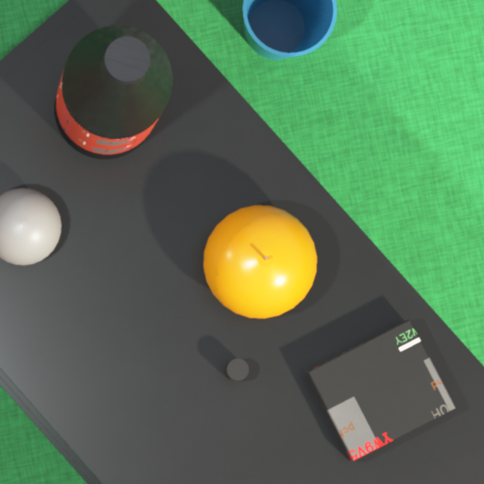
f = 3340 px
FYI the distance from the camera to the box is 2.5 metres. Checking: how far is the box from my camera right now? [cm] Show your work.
Distance from the camera ≈ 250.0 cm (given)
There's nothing to calculate: the depth is 250.0 cm.
